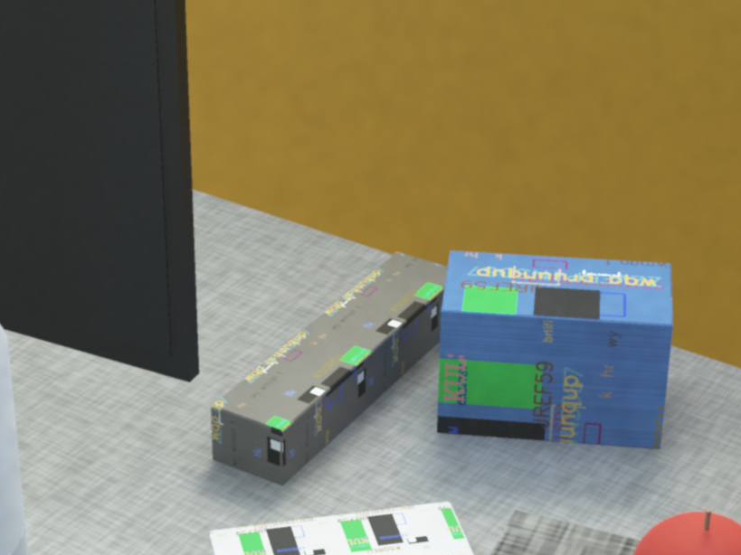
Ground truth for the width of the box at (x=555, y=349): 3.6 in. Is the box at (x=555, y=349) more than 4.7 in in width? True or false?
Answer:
False.
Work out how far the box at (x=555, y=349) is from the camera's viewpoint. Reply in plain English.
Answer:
Depth: 32.8 in.
